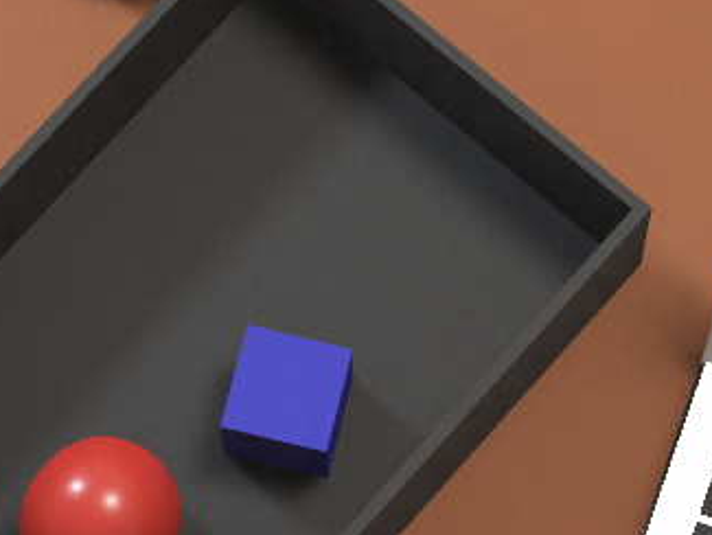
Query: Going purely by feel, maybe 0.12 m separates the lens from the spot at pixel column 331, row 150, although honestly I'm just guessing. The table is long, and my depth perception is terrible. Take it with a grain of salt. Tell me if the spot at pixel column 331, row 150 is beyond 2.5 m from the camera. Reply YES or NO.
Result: NO
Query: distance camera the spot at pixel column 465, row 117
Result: 1.75 m
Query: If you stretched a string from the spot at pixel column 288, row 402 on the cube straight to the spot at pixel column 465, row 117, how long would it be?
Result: 0.14 m
